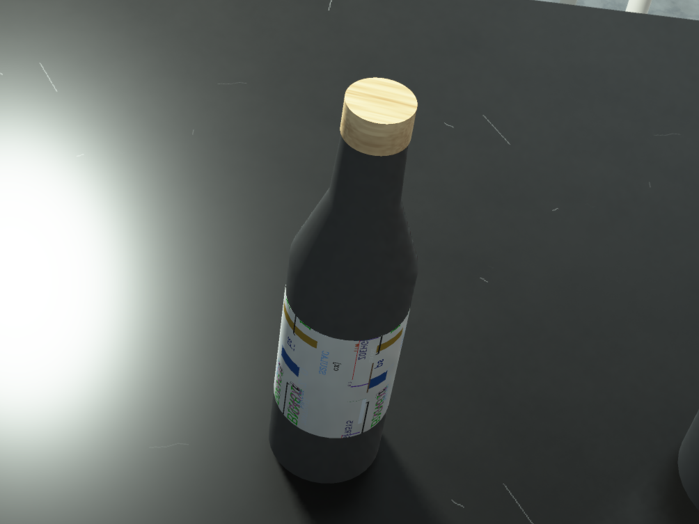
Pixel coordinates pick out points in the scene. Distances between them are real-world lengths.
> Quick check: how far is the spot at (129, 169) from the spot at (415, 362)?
0.231 meters.
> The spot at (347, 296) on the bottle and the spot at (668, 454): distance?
0.244 meters.
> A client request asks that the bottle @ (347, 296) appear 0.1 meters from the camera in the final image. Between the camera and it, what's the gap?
0.554 meters.
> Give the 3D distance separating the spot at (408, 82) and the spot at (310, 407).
0.358 meters.
